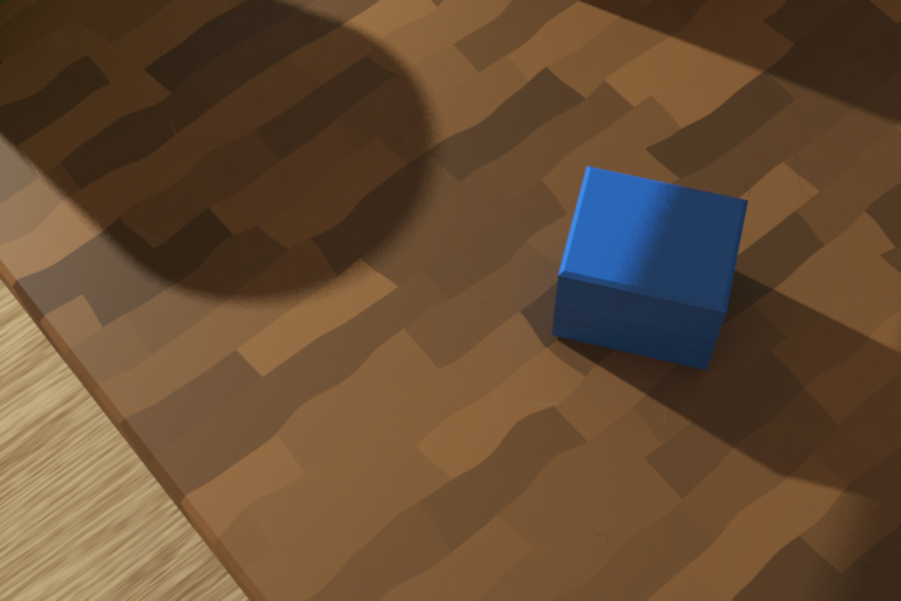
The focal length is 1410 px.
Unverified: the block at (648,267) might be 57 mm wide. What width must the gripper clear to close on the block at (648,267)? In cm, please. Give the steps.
Depth ≈ 36.0 cm
Opposite edges: (565, 250), (731, 286)
Apparent size = √((731 − 565)² + (286 − 250)²) = 170 px
Physical size = depth × apparent size ÷ focal length = 36.0 × 170 ÷ 1410 = 4.3 cm
